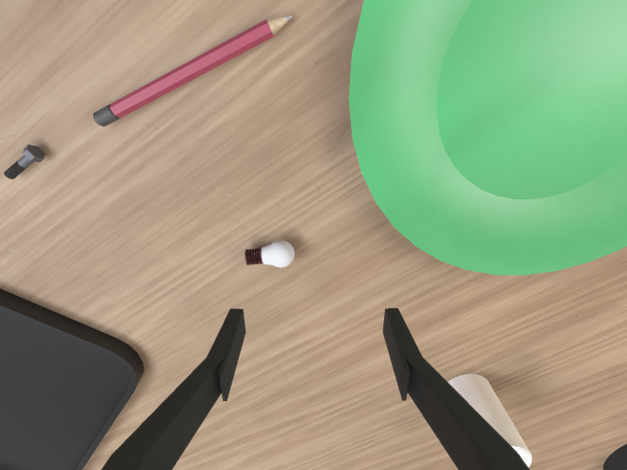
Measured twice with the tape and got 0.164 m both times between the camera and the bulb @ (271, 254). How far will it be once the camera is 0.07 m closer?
0.094 m
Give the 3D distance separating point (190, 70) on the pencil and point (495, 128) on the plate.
Approx. 0.135 m
